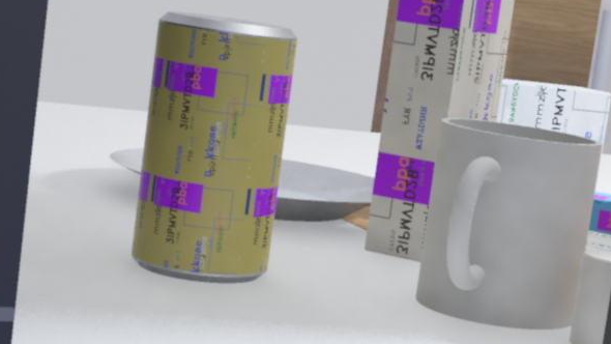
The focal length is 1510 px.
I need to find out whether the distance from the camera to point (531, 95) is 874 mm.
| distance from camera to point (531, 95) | 1051 mm |
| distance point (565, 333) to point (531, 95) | 372 mm |
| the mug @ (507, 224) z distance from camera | 692 mm |
